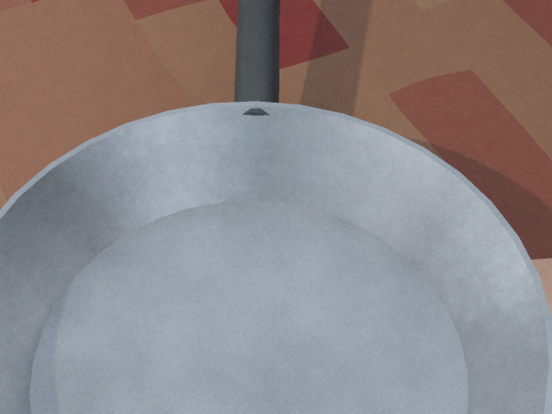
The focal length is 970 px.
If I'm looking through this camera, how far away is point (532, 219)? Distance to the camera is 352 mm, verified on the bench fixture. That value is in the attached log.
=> 352 mm.
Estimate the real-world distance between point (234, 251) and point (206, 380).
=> 51 mm.
